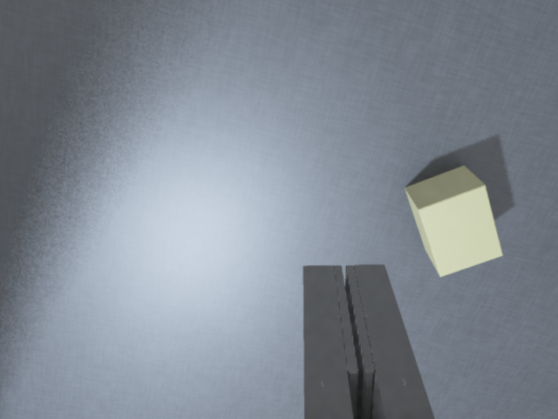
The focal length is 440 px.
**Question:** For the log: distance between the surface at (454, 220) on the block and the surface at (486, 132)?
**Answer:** About 6.1 centimetres.

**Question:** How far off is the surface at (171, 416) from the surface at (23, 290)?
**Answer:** About 15.4 centimetres.

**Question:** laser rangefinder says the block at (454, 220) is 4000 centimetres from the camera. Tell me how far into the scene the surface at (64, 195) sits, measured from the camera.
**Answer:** About 29 centimetres.

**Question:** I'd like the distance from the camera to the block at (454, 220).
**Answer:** I think there's been a mix-up: it looks like 25.1 centimetres, not 4000 centimetres.

